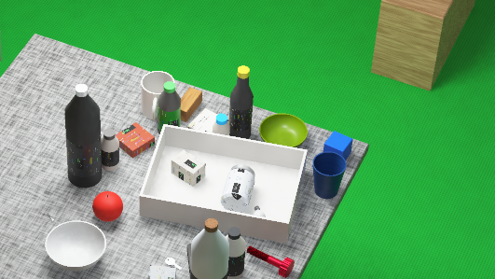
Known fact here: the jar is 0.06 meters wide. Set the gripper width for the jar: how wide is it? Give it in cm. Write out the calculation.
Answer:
True span = 6.0 cm (as stated)
No estimate is needed, so the answer is 6.0 cm.
